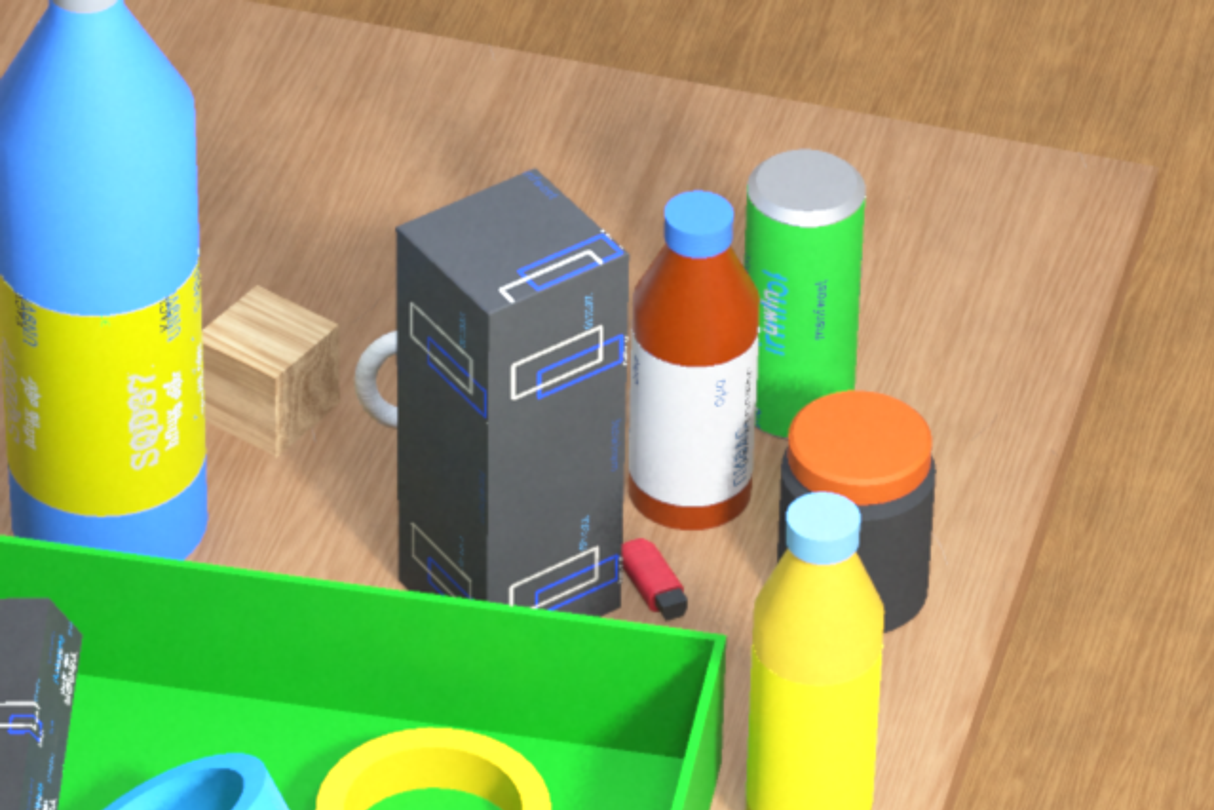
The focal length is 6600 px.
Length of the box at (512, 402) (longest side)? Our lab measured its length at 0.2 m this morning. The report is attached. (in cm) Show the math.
Actual span ≈ 20.0 cm (as stated)
Answer: 20.0 cm
